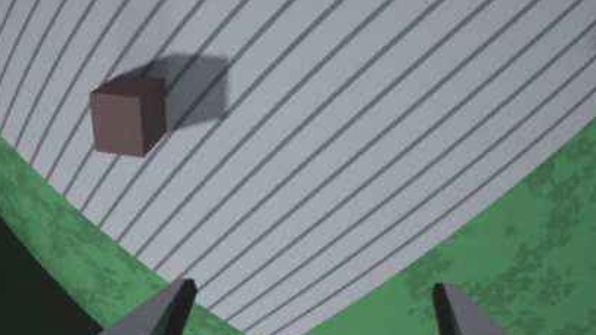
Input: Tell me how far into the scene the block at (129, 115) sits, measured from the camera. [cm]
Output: 20.6 cm.
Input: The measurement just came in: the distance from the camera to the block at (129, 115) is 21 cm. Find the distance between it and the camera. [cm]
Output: 21 cm.
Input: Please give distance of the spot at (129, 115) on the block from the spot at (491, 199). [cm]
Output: 22.9 cm.
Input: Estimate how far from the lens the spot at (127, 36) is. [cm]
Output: 22.5 cm.
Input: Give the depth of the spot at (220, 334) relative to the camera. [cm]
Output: 33.9 cm.
